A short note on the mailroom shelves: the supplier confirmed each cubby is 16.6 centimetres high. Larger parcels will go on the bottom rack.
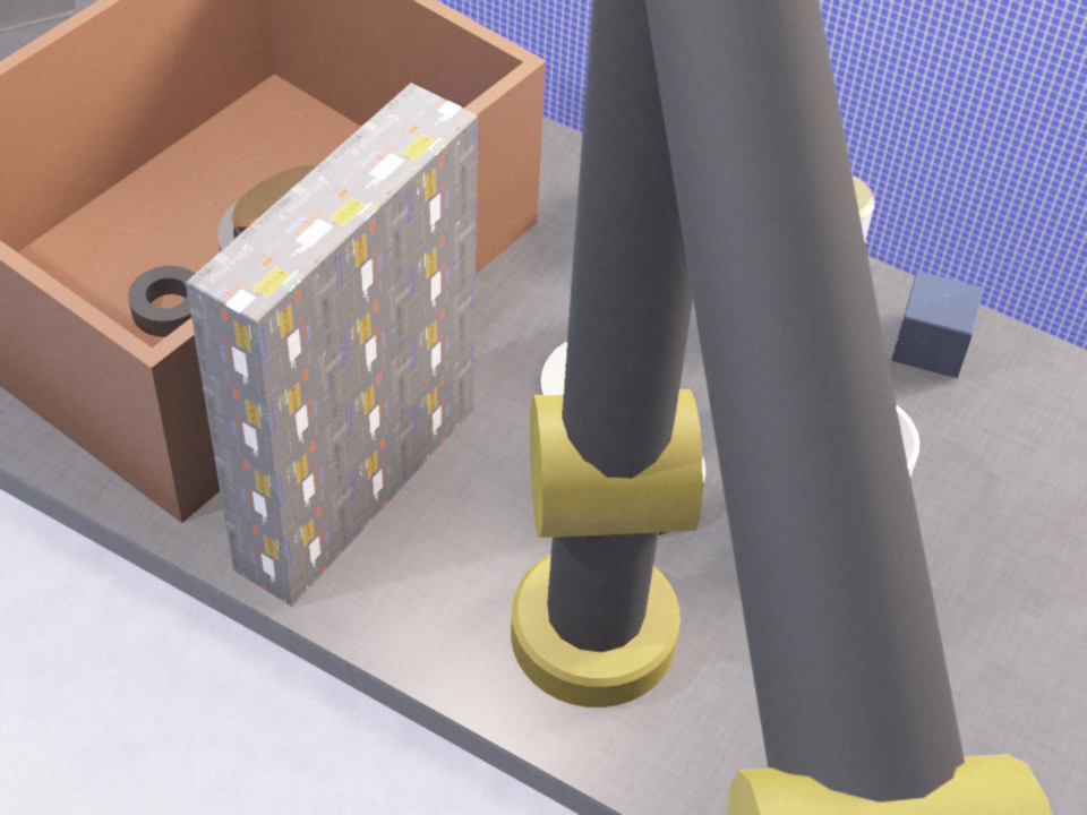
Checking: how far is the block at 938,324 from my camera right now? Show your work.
Real span ≈ 5.2 cm
Endpoints: (904, 315), (972, 333)
Span in pixels = √((972 - 904)² + (333 - 315)²) = 70 px
Focal length ≈ 1790 px
Depth = focal length × real span / span in pixels = 1790 × 5.2 / 70 = 133.0 cm
